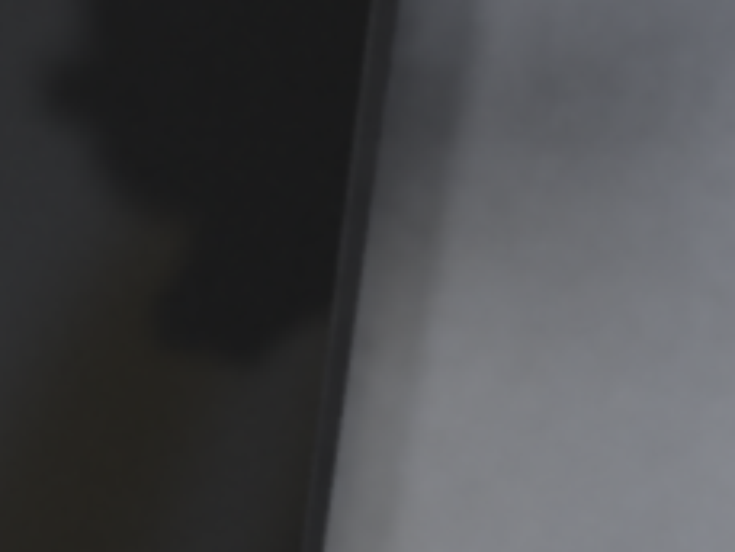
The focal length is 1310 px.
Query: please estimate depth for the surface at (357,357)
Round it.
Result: 5 in
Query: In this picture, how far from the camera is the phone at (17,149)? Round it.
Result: 5 in
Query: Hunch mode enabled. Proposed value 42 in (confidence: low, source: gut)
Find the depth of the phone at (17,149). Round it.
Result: 5 in
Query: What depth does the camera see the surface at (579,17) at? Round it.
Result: 5 in
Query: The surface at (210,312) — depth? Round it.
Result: 5 in
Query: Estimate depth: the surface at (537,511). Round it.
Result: 5 in
